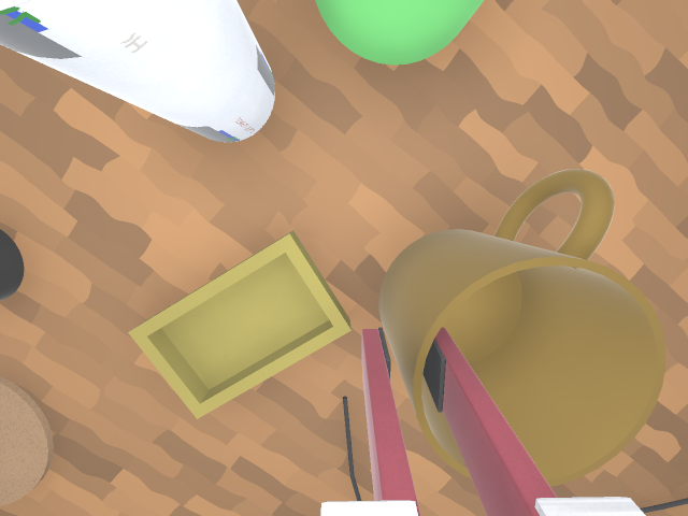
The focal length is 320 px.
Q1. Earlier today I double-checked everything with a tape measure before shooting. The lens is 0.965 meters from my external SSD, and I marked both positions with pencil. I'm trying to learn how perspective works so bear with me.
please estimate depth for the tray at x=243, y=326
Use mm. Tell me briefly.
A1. 194 millimeters.

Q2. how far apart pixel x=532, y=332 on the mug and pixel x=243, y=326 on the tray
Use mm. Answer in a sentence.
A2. I'd say 168 millimeters.

